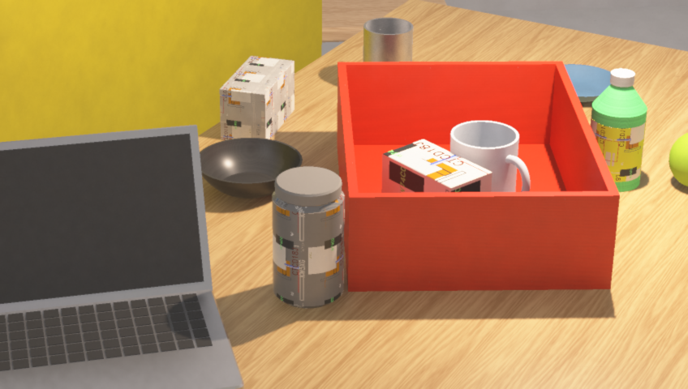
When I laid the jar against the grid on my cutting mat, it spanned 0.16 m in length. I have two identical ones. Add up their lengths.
0.32 m

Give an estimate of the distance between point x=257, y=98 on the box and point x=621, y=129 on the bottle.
0.5 m

